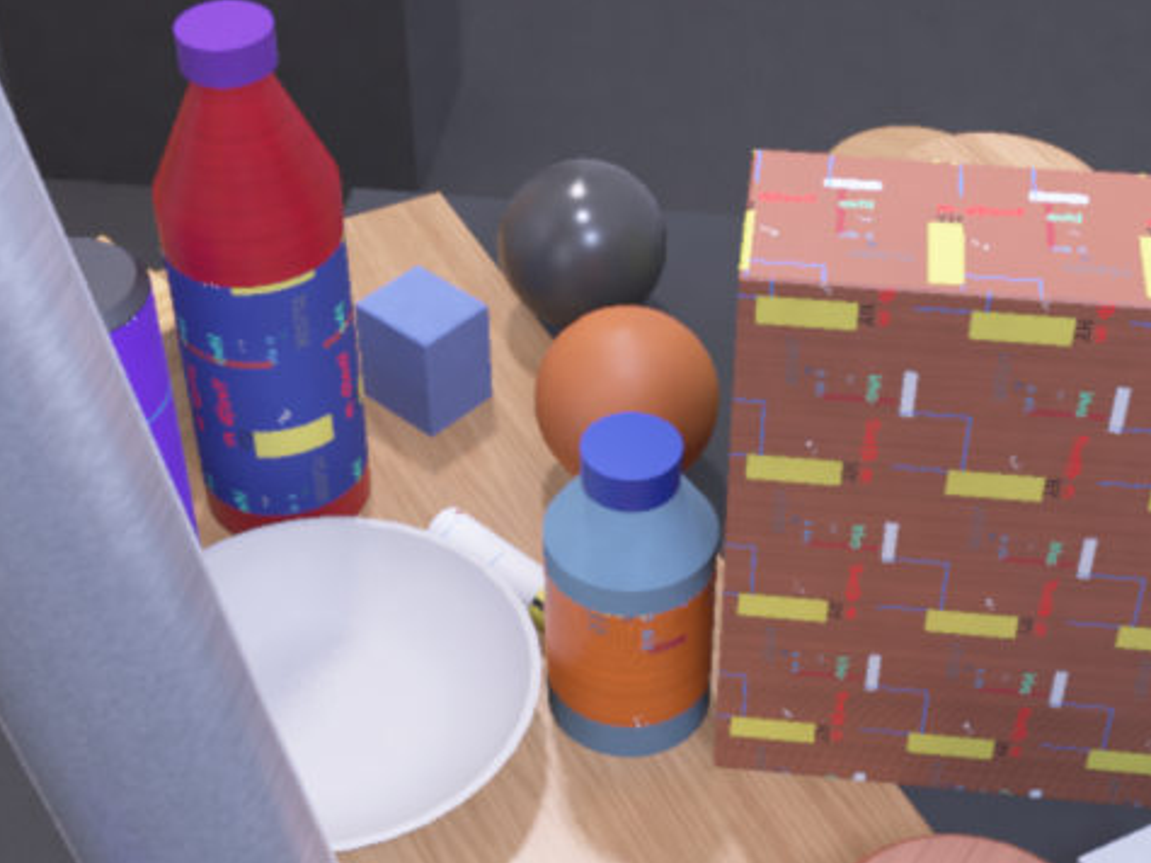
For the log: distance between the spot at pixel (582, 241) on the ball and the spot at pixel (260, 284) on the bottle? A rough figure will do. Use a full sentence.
A string stretched from the spot at pixel (582, 241) on the ball to the spot at pixel (260, 284) on the bottle would measure 16 cm.
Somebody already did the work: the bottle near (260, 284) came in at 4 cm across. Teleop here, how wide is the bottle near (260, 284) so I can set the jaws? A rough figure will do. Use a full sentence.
Width-wise, the bottle near (260, 284) comes in at 4 cm.
